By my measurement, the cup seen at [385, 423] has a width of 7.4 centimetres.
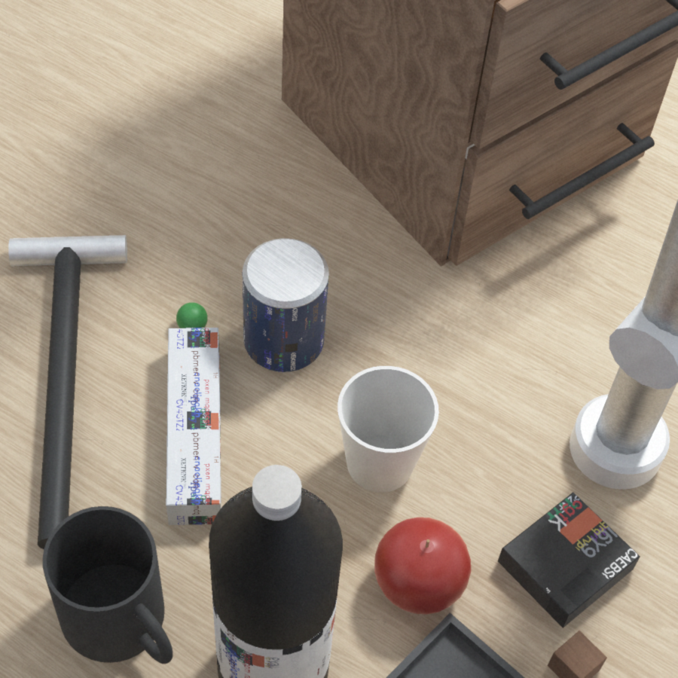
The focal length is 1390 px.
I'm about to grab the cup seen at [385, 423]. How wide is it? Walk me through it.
Real size ≈ 7.4 cm (as stated)
No estimate is needed, so the answer is 7.4 cm.
